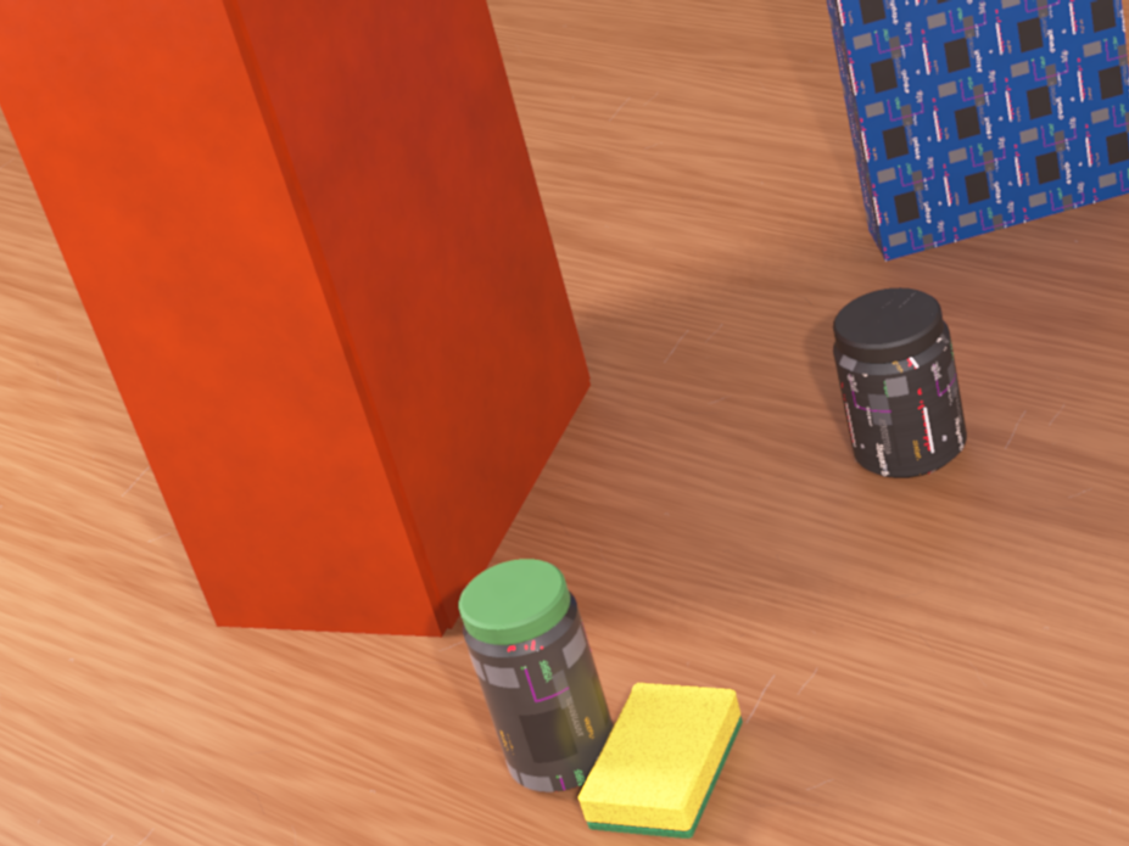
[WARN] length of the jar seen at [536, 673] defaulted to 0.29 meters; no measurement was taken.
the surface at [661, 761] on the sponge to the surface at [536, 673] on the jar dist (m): 0.09
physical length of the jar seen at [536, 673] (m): 0.14
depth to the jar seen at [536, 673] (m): 1.31
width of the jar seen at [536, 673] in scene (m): 0.06
